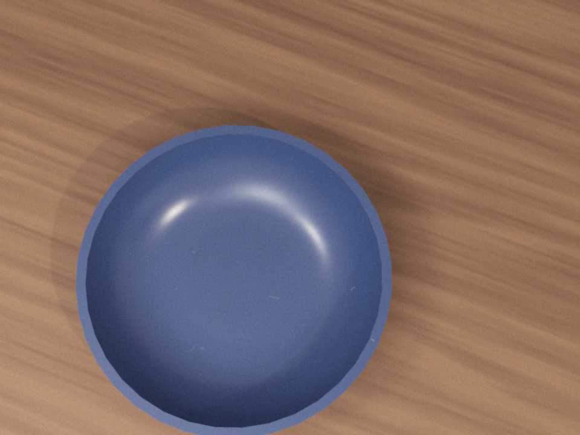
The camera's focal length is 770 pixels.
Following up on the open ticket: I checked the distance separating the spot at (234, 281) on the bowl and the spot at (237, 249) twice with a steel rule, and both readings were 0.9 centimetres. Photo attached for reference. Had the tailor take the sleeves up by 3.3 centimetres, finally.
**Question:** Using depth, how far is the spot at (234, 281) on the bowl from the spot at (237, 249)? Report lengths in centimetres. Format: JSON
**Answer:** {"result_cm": 0.9}

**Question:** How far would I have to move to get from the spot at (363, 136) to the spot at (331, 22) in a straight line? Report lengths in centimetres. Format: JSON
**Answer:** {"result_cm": 3.8}

